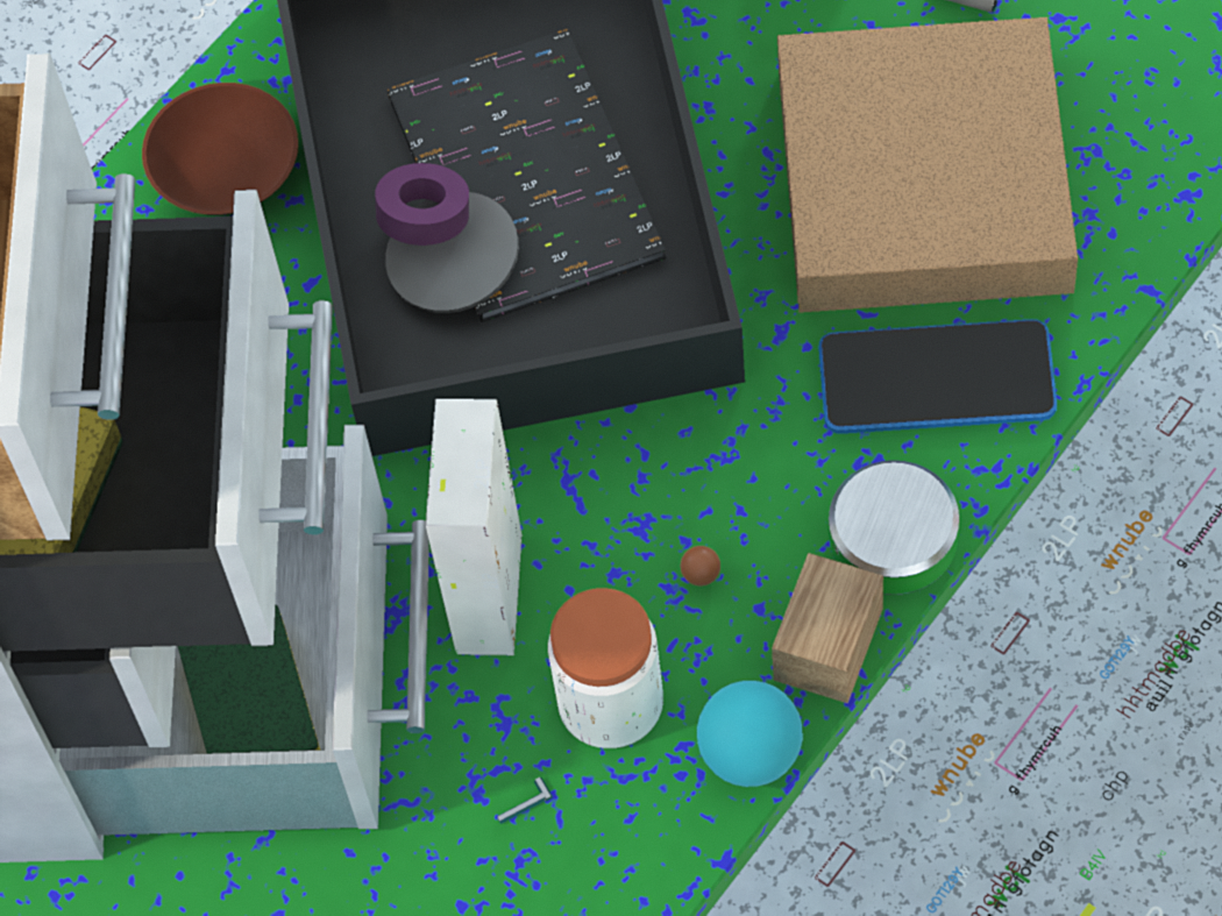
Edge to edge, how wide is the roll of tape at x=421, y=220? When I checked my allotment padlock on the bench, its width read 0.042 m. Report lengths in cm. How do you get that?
Depth ≈ 242.1 cm
Edge pixels: (376, 204), (468, 204)
Apparent size = 468 − 376 = 92 px
Focal length ≈ 3570 px
Actual size = depth × apparent size / focal length = 242.1 × 92 / 3570 = 6.2 cm
